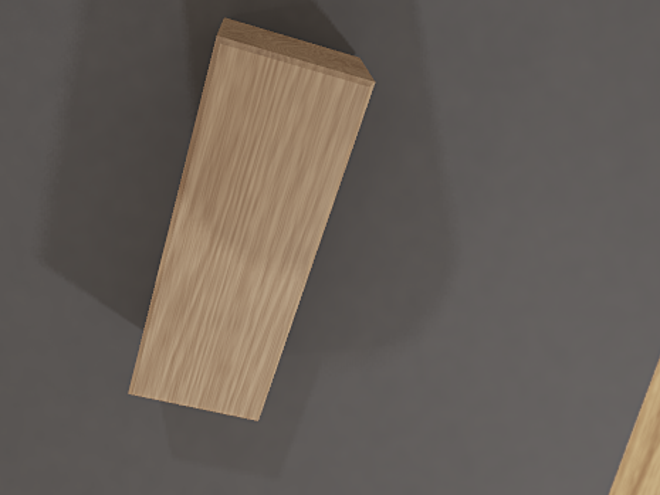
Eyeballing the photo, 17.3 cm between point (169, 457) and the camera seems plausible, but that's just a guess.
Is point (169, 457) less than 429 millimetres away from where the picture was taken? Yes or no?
Yes.
